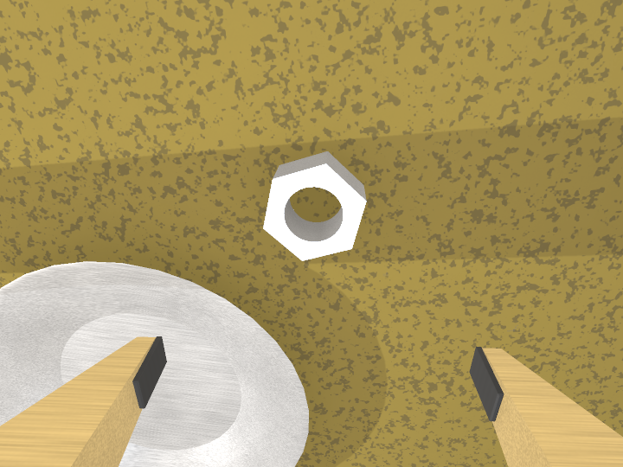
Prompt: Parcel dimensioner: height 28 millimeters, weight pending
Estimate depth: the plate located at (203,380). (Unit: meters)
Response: About 0.232 meters from the camera.

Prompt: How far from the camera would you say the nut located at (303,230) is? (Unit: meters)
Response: I'd estimate 0.18 meters.

